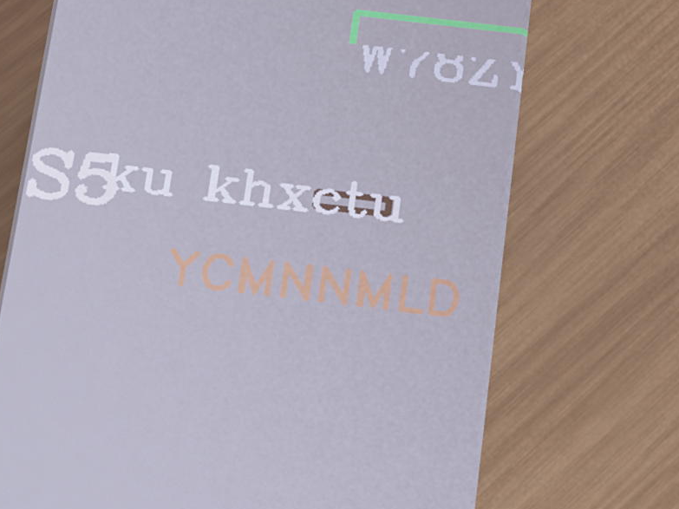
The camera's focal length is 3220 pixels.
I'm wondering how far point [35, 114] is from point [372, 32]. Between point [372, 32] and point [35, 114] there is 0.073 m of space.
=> 0.073 m.
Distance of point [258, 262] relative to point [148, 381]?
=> 0.034 m.
